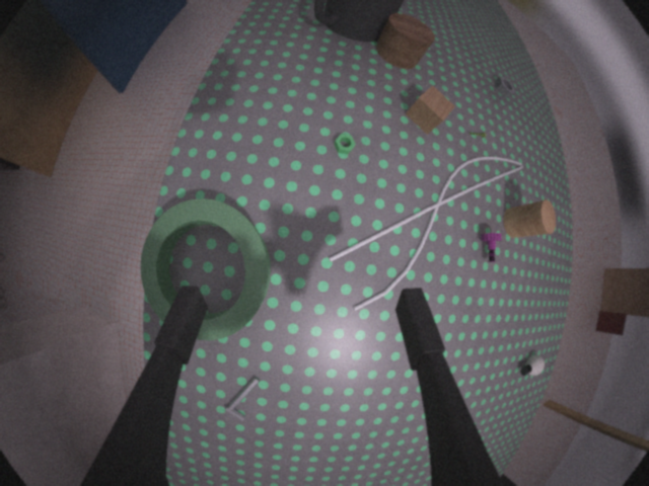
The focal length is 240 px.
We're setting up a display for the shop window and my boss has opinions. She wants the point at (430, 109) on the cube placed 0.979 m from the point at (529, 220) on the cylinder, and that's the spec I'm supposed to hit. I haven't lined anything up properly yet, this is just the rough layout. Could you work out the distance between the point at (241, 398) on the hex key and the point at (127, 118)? About 1.322 m.
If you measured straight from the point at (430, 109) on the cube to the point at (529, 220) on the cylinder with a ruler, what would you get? About 0.159 m.
